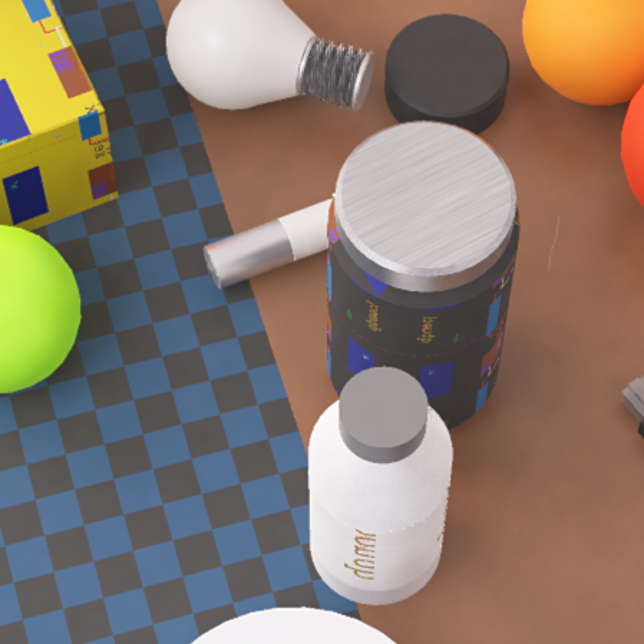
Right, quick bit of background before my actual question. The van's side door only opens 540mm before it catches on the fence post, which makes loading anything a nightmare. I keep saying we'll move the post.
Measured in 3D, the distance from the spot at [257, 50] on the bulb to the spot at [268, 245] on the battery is 79mm.
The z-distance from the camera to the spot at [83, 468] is 858mm.
